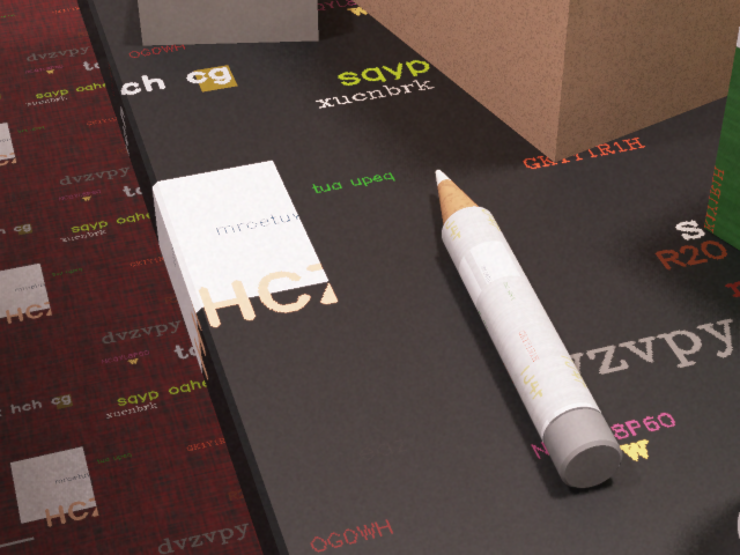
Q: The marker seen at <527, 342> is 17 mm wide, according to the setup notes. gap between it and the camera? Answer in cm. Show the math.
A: Physical span = 1.7 cm (given)
Opposite edges: (493, 339), (545, 313)
Span in pixels = sqrt((545 - 493)^2 + (339 - 313)^2) = 58 px
Focal length ≈ 1480 px
Depth = focal length * physical span / span in pixels = 1480 * 1.7 / 58 = 43.4 cm
